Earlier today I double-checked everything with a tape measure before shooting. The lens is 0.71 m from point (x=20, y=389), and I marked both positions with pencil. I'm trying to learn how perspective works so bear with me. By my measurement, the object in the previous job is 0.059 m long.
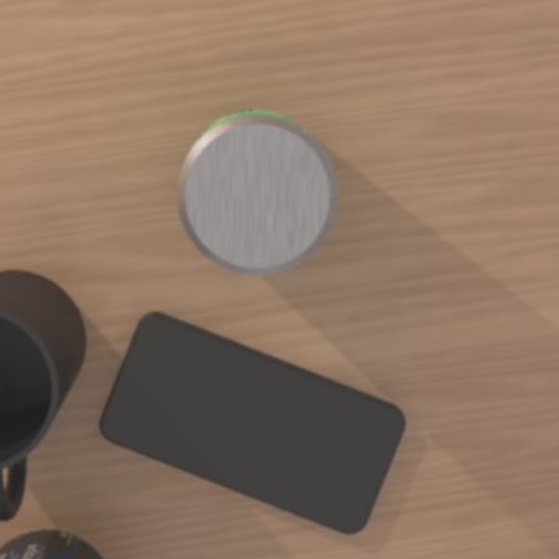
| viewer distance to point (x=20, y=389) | 0.71 m |
